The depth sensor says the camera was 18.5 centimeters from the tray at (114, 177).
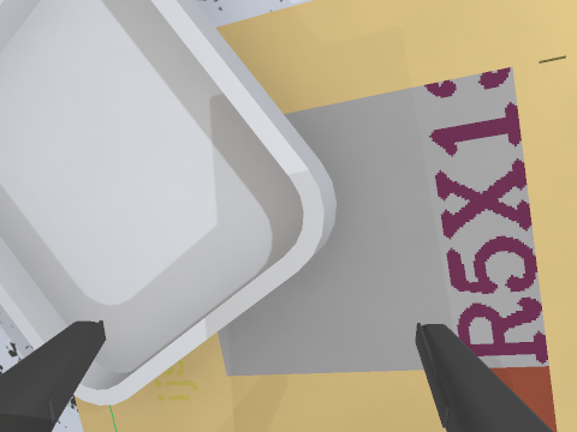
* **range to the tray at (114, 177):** 18.5 centimeters
